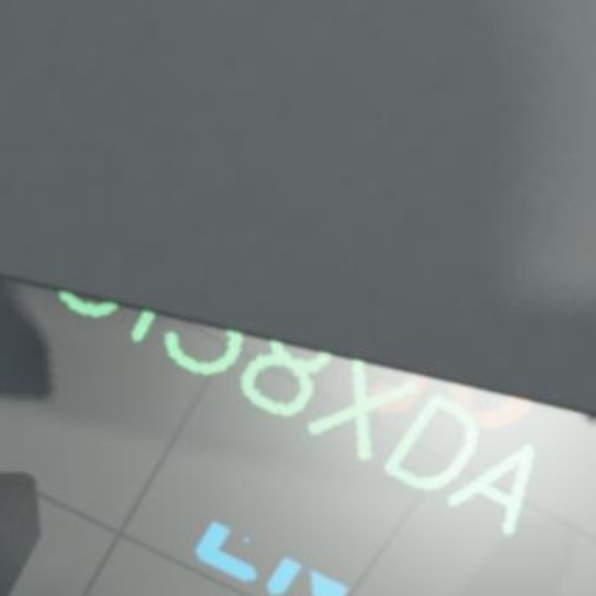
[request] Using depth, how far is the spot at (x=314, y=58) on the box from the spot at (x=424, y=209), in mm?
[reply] 16
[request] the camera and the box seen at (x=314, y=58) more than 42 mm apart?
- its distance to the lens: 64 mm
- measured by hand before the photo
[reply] yes
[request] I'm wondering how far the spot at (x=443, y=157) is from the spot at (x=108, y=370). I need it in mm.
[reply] 56
